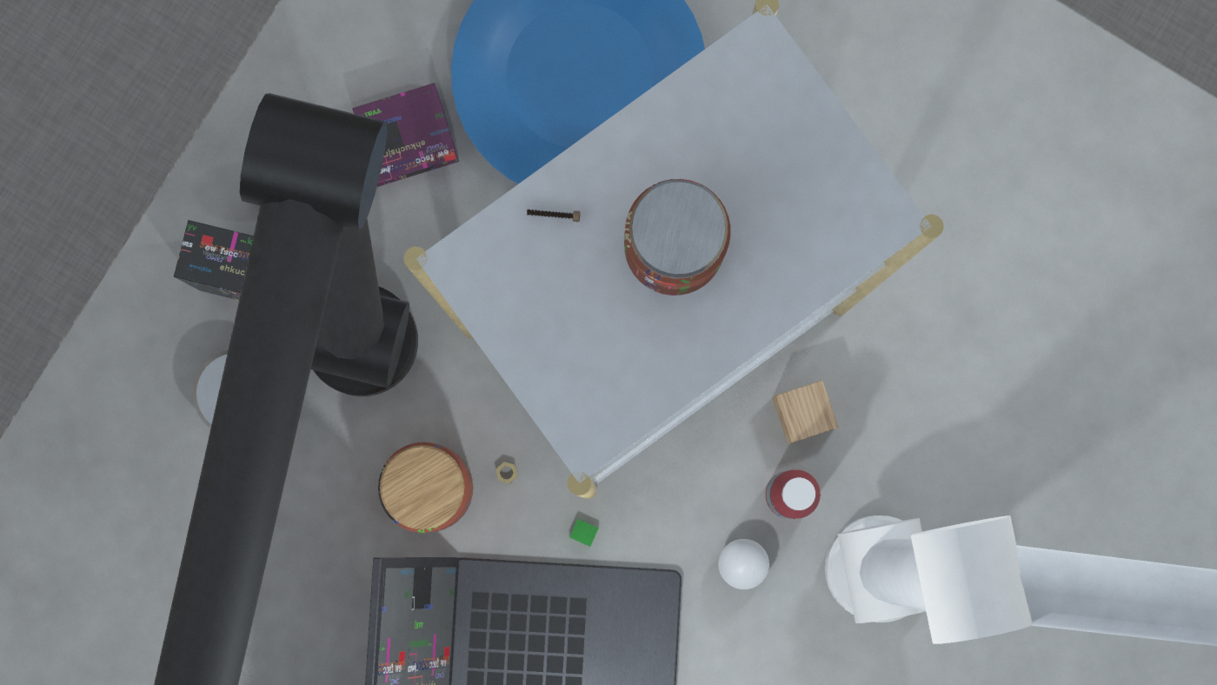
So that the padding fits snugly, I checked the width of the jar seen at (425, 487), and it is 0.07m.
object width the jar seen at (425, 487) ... 0.07m.
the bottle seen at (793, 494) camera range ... 1.83m.
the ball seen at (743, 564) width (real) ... 0.04m.
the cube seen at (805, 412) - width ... 0.04m.
